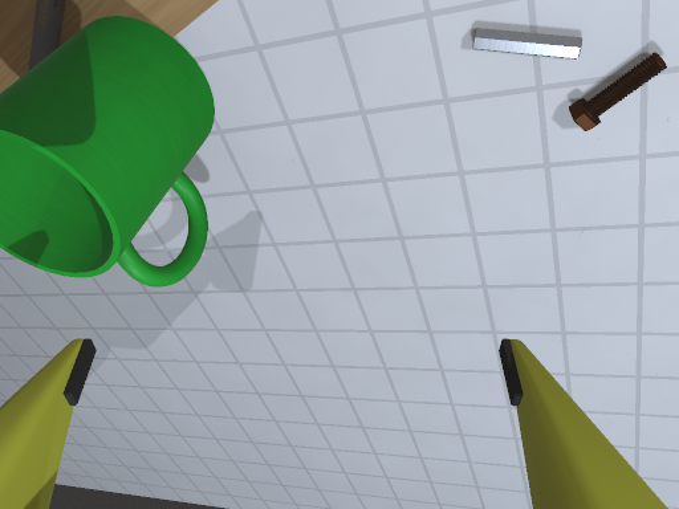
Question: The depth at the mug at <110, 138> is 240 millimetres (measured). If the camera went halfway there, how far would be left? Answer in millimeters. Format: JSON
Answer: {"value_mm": 120}

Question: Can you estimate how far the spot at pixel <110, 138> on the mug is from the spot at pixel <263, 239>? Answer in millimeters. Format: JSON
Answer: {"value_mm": 139}

